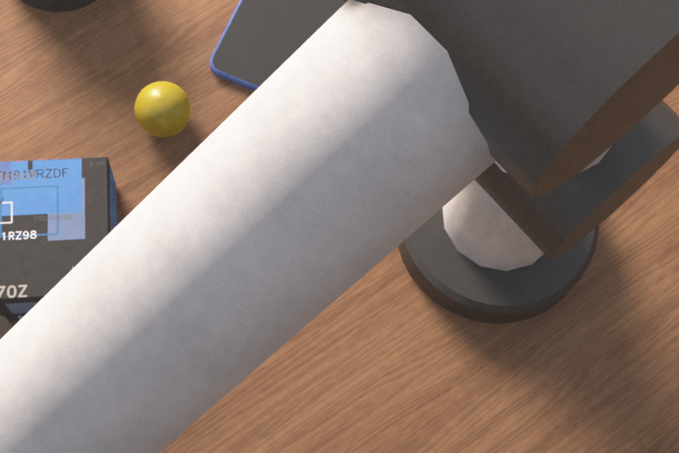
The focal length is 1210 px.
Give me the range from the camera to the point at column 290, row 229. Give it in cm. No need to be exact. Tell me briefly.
44 cm, roughly.

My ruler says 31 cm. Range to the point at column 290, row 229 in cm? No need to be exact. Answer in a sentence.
The answer is 31 cm.

